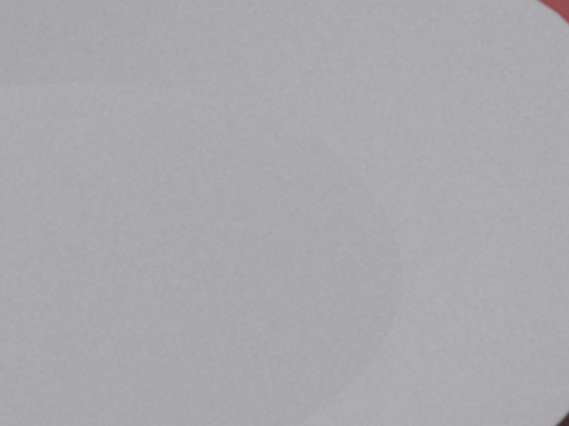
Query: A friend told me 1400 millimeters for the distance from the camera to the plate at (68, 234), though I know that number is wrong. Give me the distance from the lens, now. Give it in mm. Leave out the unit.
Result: 647
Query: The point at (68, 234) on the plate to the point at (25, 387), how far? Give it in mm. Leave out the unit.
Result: 49
